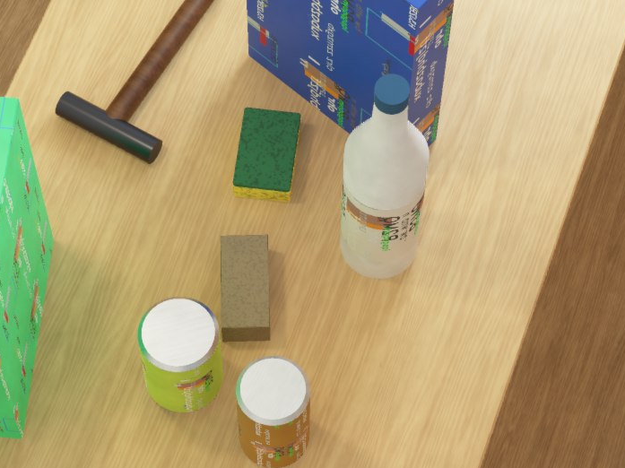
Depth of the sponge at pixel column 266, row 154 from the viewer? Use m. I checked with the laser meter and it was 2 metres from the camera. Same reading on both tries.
The answer is 2 metres.
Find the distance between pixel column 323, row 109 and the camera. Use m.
That's 2.05 metres.
